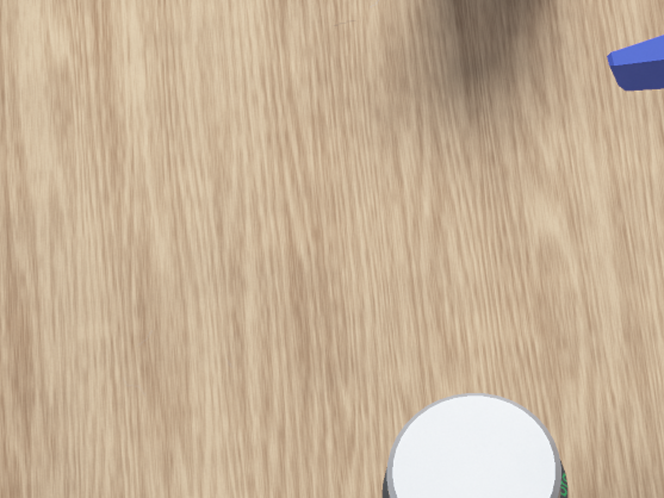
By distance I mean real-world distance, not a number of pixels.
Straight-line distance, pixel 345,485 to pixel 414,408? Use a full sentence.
As the crow flies, pixel 345,485 to pixel 414,408 is 39 millimeters.

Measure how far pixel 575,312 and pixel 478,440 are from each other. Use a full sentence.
A straight line from pixel 575,312 to pixel 478,440 would be 140 millimeters long.

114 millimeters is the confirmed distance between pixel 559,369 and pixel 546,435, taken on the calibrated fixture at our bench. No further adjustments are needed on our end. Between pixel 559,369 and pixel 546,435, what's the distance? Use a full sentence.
From pixel 559,369 to pixel 546,435 it is 114 millimeters.

